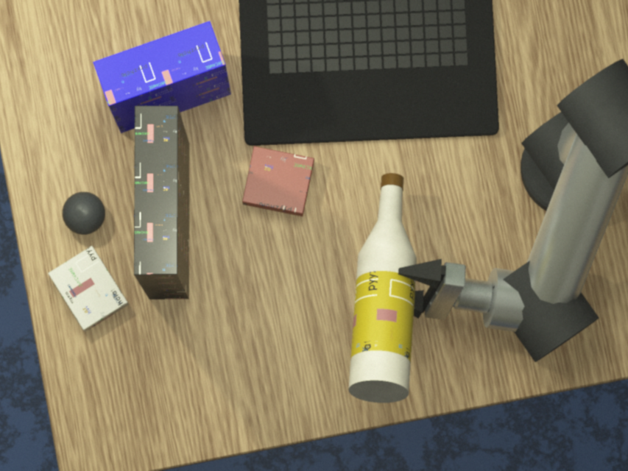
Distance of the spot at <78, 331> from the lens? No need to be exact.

Approximately 11 feet.

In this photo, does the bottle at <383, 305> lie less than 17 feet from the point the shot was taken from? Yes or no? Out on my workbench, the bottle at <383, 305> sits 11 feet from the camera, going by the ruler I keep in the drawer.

yes

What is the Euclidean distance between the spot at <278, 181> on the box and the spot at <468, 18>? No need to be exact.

I get 1 foot.

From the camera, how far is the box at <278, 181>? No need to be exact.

11 feet.

